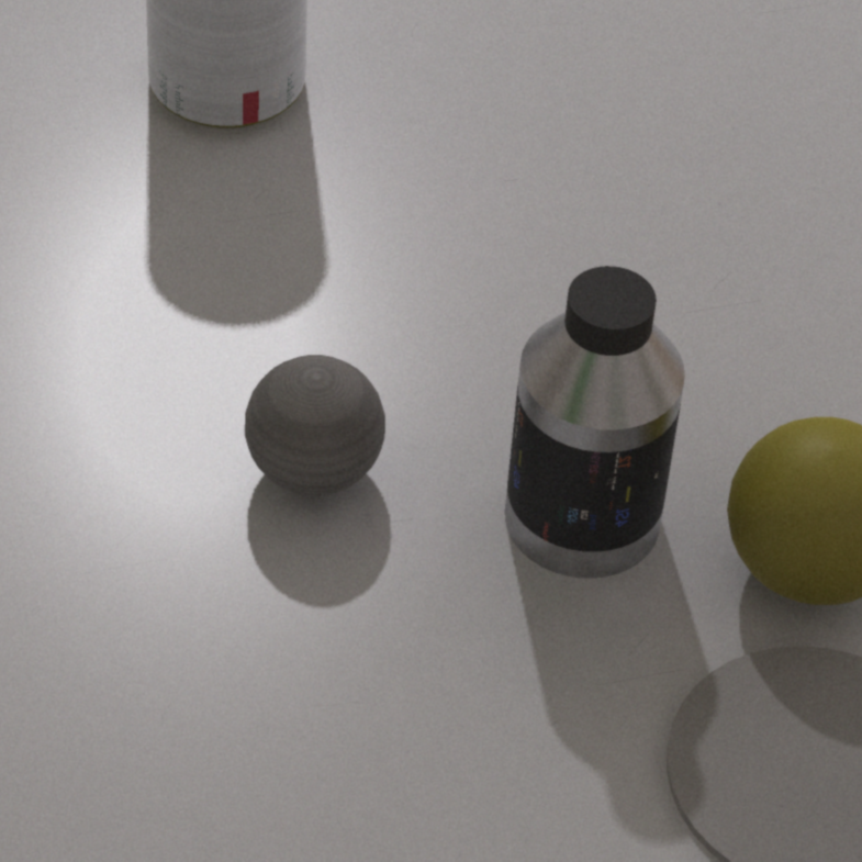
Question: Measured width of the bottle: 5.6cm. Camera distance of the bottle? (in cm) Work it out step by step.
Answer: Real size ≈ 5.6 cm (as stated)
Opposite edges: (515, 410), (675, 433)
Size in pixels = sqrt((675 - 515)^2 + (433 - 410)^2) = 162 px
Focal length ≈ 2920 px
Depth = focal length * real size / size in pixels = 2920 * 5.6 / 162 = 100.9 cm
